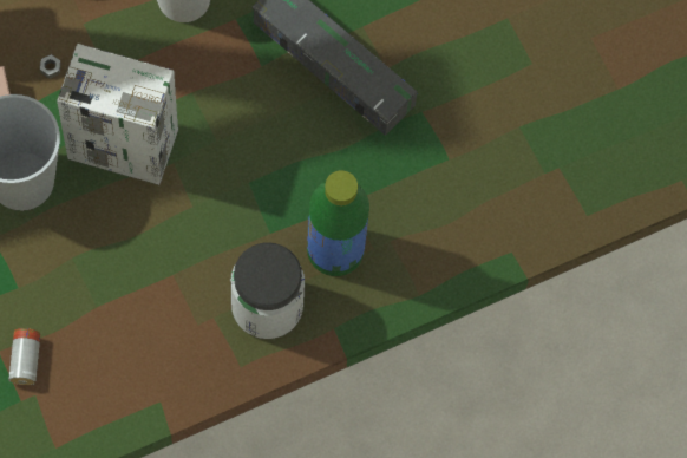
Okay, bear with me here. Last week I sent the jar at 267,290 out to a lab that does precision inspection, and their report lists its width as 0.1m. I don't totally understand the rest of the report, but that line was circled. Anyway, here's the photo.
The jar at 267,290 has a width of 0.1m.
